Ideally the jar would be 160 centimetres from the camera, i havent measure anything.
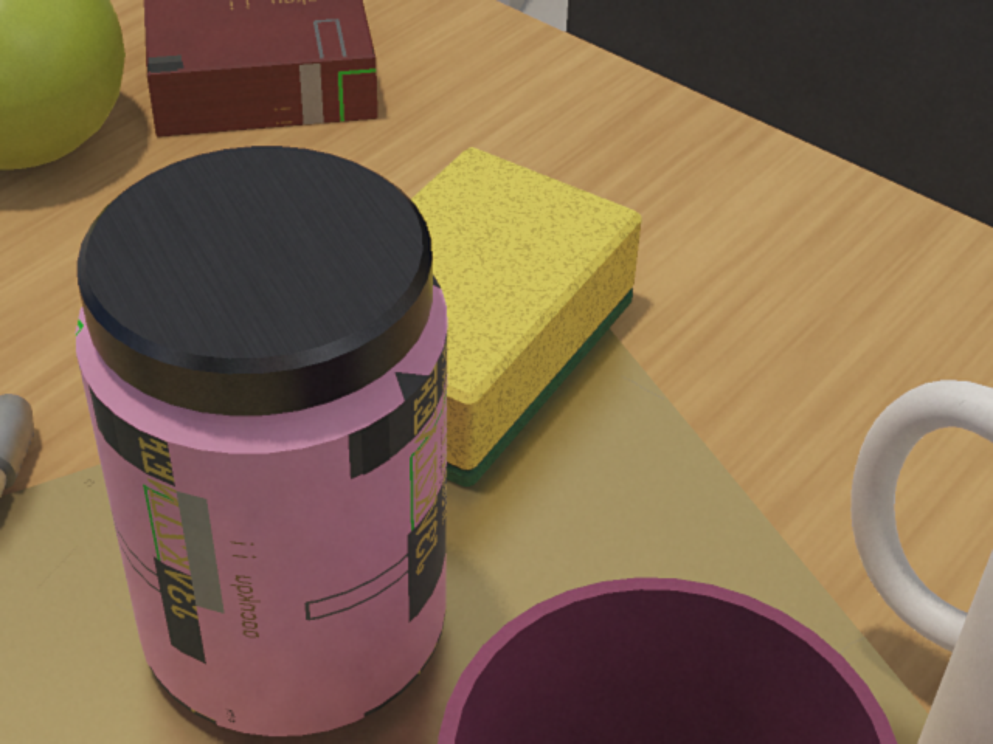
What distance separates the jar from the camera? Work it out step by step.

True size ≈ 7.2 cm
Edges: (96, 440), (446, 440)
Size in pixels = 446 - 96 = 350 px
Focal length ≈ 1560 px
Depth = focal length · true size / size in pixels = 1560 · 7.2 / 350 = 32.1 cm
